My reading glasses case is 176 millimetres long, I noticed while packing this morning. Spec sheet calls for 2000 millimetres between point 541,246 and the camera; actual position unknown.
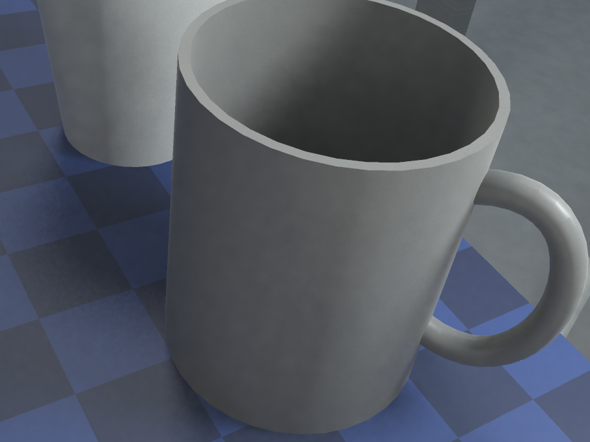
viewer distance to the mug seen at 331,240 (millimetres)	199
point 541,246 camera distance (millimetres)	1736
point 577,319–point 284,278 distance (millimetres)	1497
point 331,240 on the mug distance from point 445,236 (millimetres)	34
